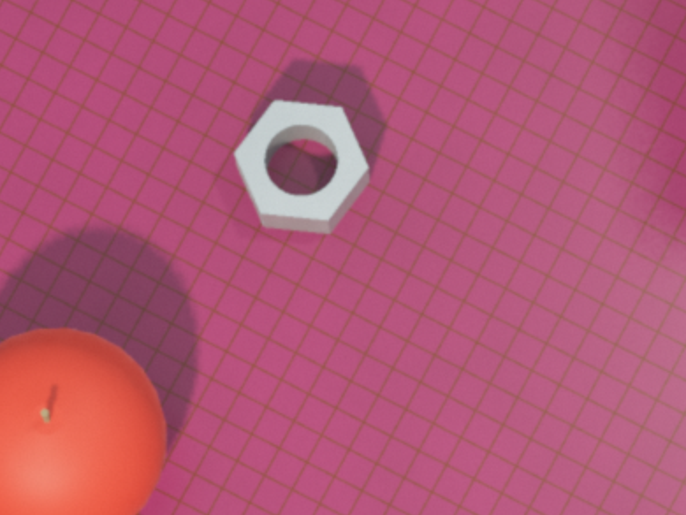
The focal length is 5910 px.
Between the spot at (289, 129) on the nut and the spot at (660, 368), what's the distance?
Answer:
Roughly 0.15 meters
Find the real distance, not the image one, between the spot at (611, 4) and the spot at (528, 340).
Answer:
Roughly 0.12 meters
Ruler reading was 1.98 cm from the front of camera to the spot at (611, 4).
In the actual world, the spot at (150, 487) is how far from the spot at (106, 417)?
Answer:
Roughly 0.03 meters
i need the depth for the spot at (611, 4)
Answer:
About 1.98 meters, going by the photo. Is 1.98 cm a typo?
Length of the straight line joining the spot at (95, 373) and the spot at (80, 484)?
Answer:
Roughly 0.04 meters
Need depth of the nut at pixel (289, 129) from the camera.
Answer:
Roughly 1.96 meters
